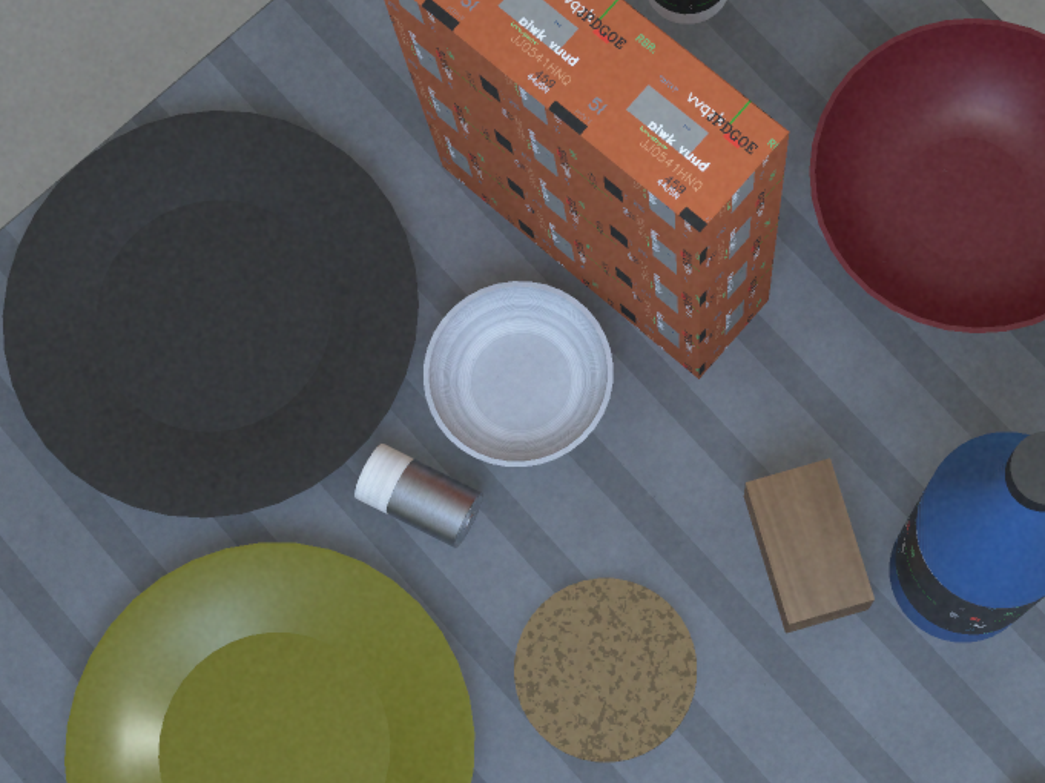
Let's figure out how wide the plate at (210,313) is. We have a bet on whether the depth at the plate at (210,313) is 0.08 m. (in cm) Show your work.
Distance ≈ 122.4 cm
Edges: (62, 462), (358, 166)
Size in the image = √((358 − 62)² + (462 − 166)²) = 419 px
Focal length ≈ 2230 px
Actual size = distance × size in the image / focal length = 122.4 × 419 / 2230 = 23.0 cm
